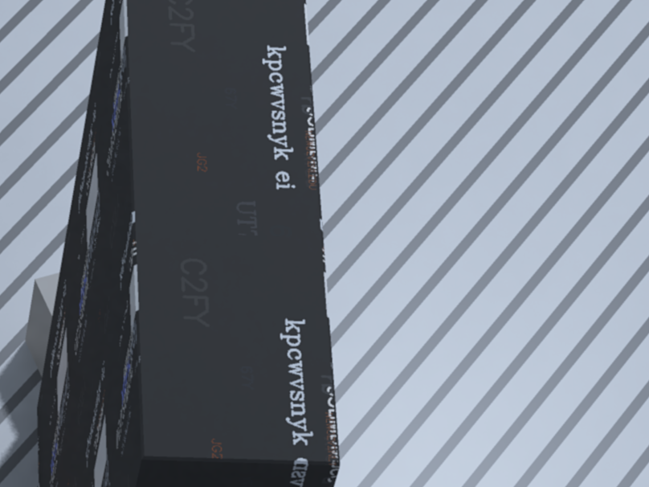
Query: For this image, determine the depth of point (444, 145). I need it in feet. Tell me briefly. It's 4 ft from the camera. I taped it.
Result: Along the camera's viewing axis, point (444, 145) is 4 ft out.
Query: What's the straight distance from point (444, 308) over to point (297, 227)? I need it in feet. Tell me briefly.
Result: Between point (444, 308) and point (297, 227), the distance is 0.9 ft.
